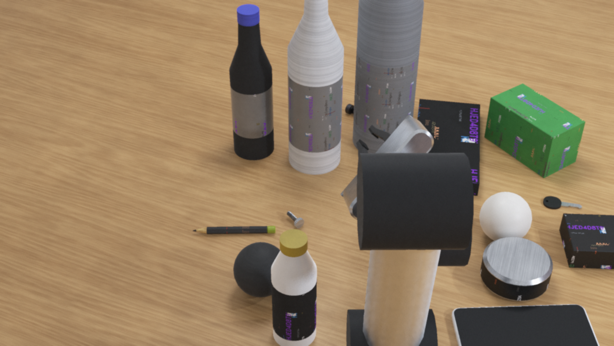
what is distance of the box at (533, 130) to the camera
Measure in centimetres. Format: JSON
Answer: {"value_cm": 122.8}
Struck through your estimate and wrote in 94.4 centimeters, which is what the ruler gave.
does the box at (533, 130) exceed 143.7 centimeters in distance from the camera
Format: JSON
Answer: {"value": false}
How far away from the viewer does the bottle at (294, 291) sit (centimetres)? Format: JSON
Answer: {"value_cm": 72.5}
